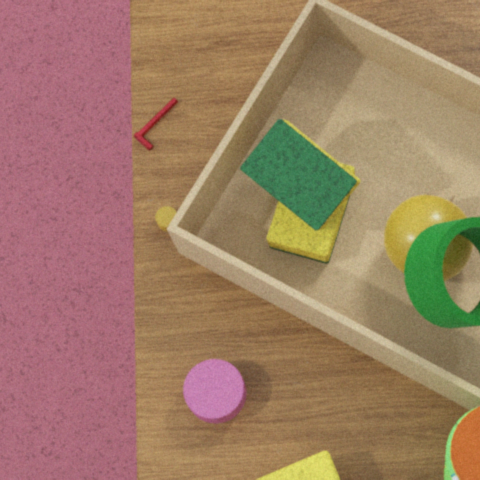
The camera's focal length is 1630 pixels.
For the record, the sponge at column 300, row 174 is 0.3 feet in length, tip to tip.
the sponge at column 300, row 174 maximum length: 0.3 feet
